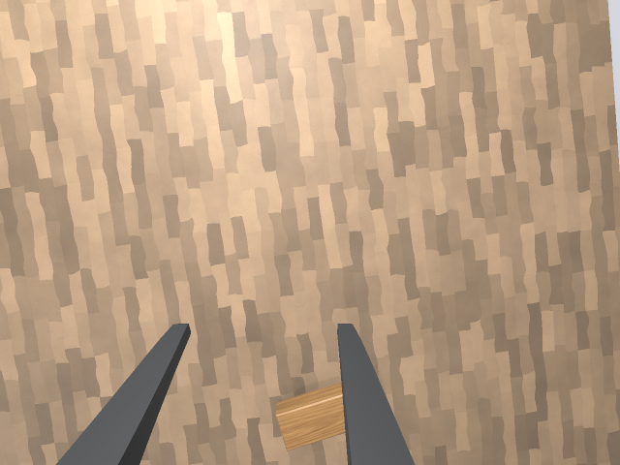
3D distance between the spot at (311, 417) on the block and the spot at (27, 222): 31 centimeters
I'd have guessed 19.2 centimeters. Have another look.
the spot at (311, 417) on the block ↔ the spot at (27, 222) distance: 31 centimeters
